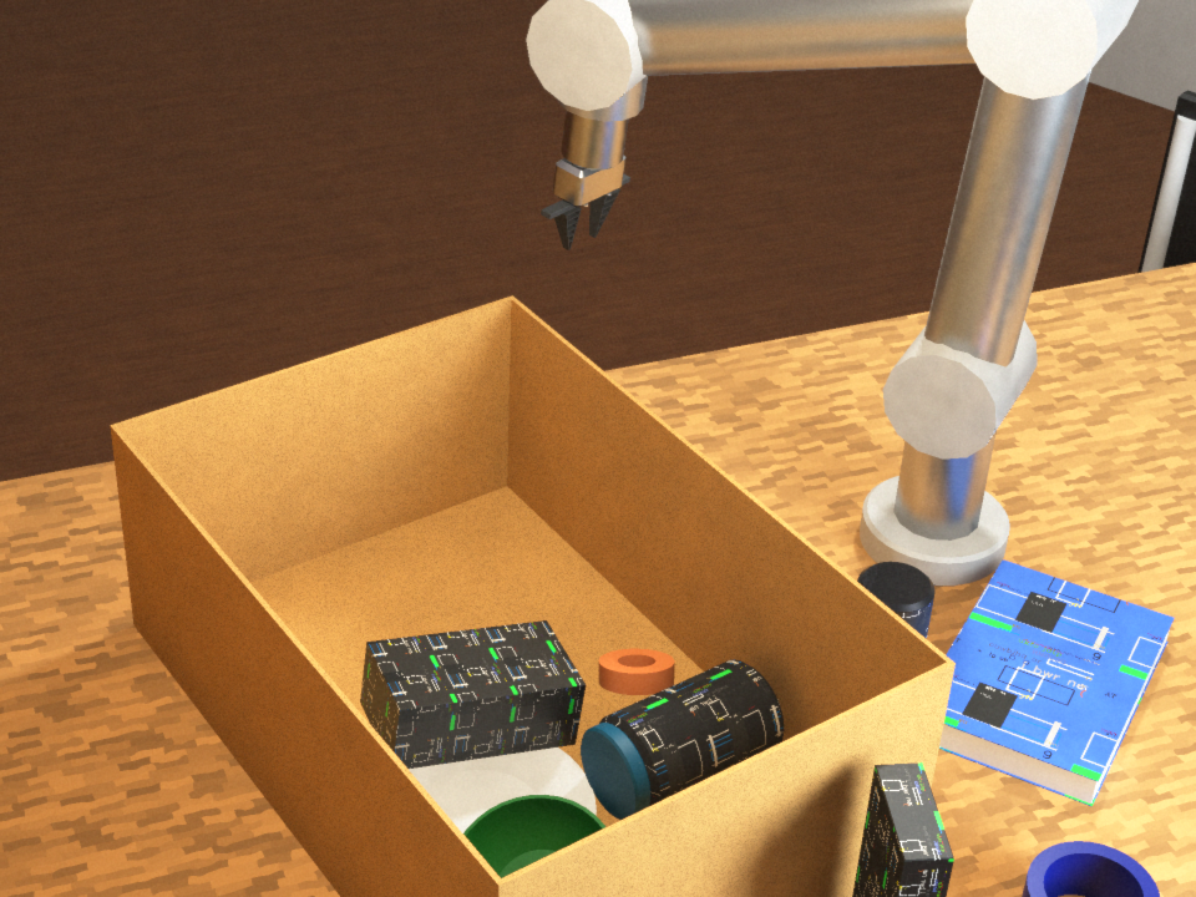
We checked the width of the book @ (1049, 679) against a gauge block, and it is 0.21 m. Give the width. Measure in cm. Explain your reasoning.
Actual size ≈ 21.0 cm (as stated)
So the width is 21.0 cm.
